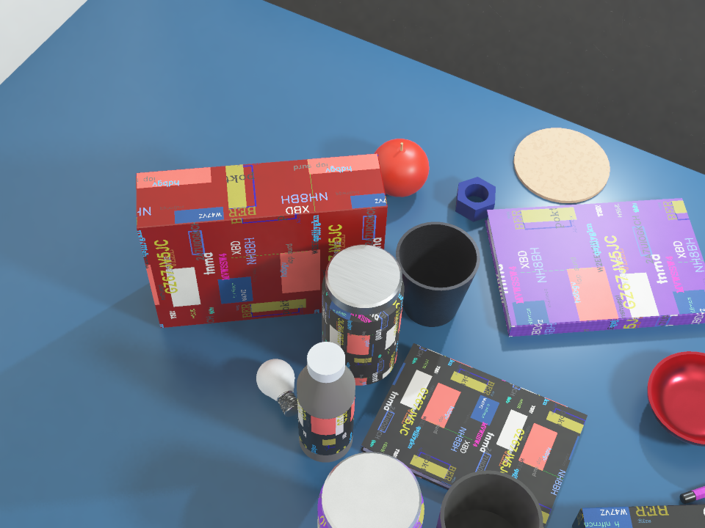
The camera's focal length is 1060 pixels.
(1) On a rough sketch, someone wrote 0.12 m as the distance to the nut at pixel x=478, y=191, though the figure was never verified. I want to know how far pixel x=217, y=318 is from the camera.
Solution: around 1.009 m
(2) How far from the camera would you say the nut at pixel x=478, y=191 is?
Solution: around 1.103 m
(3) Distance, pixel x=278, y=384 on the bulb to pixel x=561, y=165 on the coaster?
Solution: around 0.406 m
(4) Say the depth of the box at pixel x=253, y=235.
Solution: around 0.907 m
